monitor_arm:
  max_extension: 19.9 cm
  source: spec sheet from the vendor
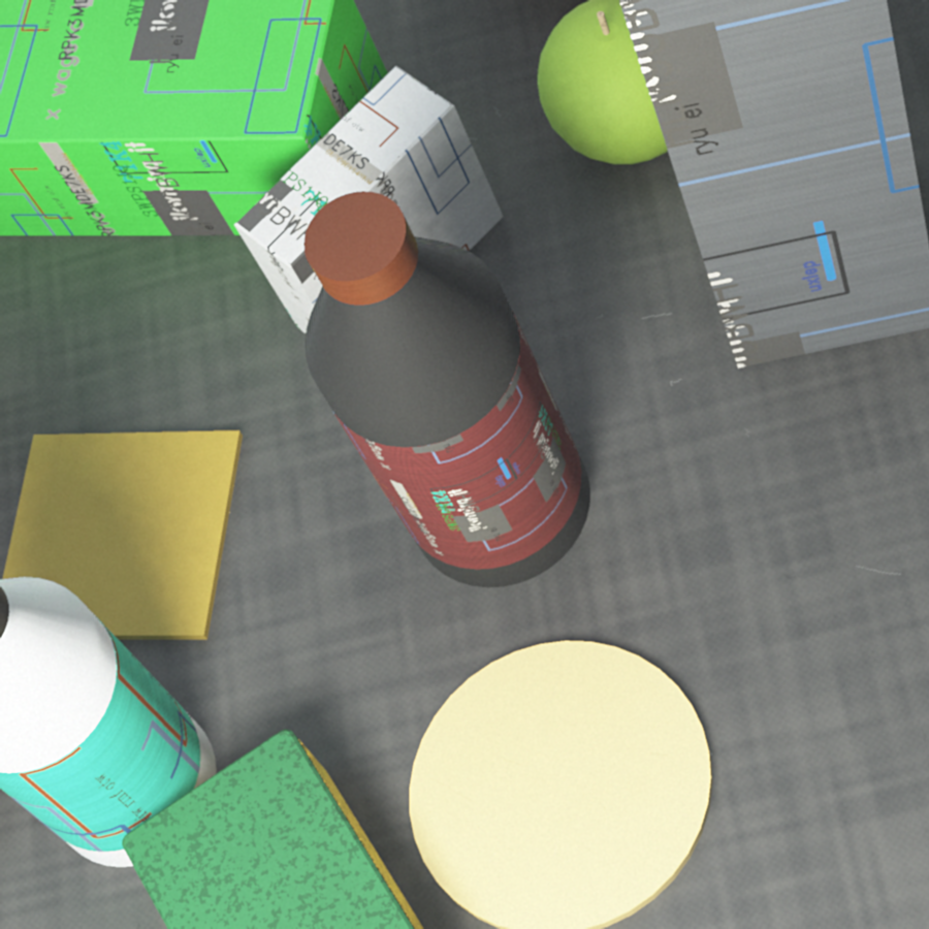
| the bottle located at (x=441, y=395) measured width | 6.1 cm |
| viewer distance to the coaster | 79.4 cm |
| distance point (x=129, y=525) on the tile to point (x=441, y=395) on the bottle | 19 cm |
